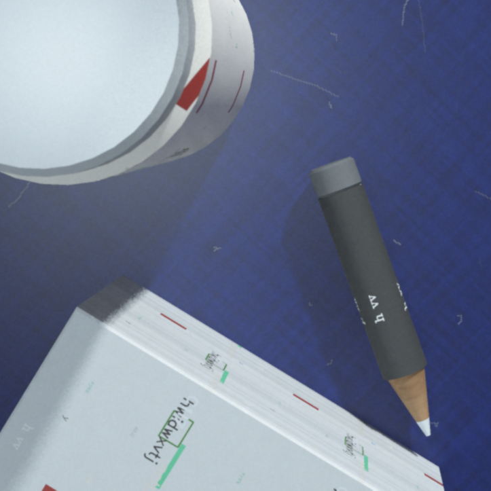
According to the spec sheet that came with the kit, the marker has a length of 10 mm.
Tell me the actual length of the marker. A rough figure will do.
10 mm can't be right. It looks like about 10 centimetres.
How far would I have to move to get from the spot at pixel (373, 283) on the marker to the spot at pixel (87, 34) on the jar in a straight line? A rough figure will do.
16 centimetres
